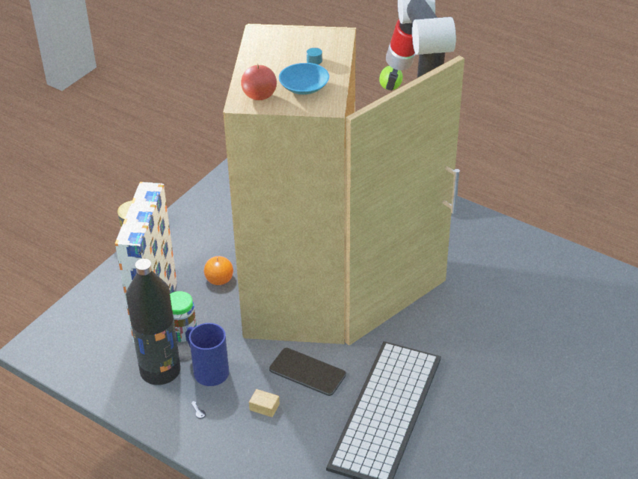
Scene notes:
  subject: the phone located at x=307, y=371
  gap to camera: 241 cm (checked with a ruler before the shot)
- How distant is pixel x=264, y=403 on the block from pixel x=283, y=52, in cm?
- 71 cm
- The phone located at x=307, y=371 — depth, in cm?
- 241 cm
